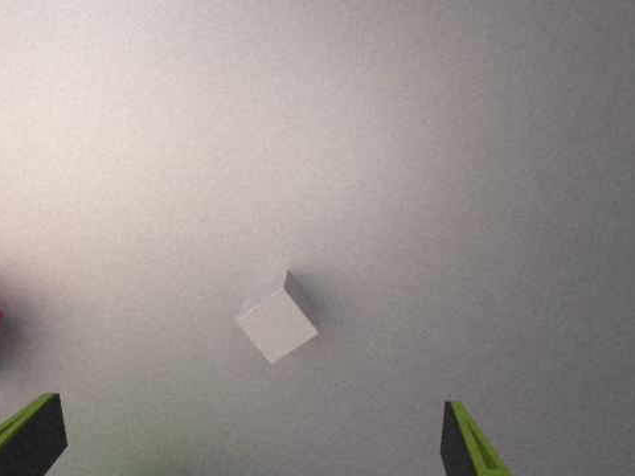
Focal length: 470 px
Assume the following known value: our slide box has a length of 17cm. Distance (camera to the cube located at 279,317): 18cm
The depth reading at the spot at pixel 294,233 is 19.6cm.
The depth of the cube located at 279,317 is 18cm.
